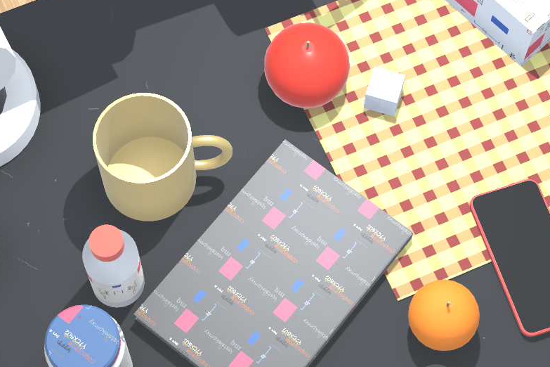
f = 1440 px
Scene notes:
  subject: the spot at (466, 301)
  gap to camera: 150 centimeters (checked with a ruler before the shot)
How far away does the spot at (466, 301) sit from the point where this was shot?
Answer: 150 centimeters
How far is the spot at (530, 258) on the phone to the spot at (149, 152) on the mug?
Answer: approx. 44 centimeters
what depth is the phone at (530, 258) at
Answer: approx. 157 centimeters
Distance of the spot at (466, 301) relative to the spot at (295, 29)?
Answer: approx. 36 centimeters
